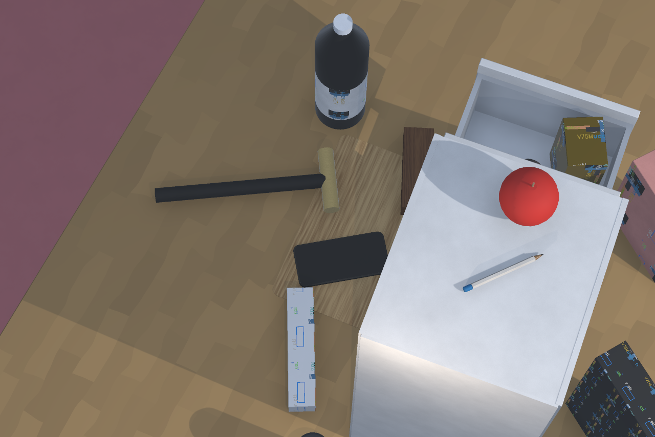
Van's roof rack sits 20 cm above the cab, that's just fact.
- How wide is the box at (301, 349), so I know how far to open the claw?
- approximately 4 cm
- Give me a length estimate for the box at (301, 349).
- approximately 20 cm
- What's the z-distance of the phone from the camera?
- approximately 250 cm
